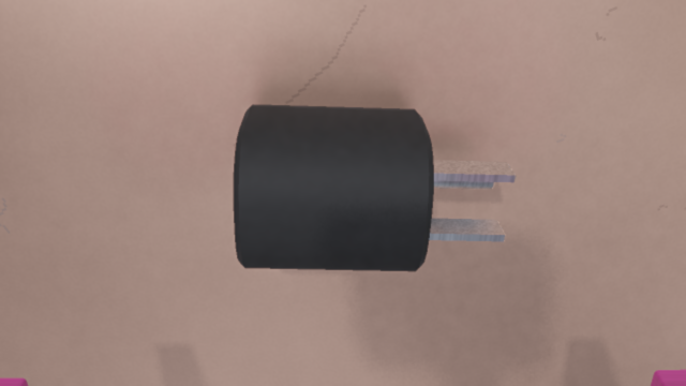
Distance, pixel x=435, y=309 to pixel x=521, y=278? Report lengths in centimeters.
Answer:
2 cm
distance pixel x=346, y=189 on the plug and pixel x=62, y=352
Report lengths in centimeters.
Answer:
10 cm
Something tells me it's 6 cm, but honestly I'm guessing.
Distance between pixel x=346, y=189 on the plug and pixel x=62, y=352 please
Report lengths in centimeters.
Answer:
10 cm
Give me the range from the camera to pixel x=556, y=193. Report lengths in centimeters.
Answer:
14 cm
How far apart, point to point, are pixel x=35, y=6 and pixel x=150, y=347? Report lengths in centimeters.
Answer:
9 cm
